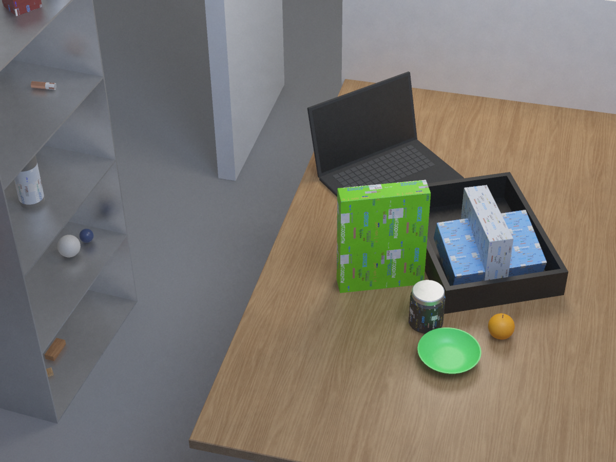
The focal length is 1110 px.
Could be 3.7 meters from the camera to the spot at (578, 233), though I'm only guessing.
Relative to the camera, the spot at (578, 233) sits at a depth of 2.84 meters.
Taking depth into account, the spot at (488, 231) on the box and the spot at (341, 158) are 0.58 meters apart.
